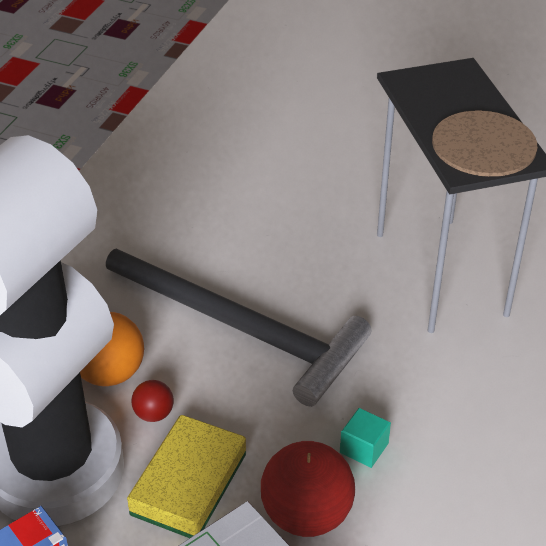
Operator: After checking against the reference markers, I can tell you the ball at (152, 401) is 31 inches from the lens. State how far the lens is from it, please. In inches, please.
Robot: 31 inches
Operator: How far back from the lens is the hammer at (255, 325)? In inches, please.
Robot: 33.6 inches
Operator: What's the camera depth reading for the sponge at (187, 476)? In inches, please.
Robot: 29.5 inches
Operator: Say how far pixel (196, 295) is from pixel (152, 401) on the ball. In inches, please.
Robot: 4.6 inches
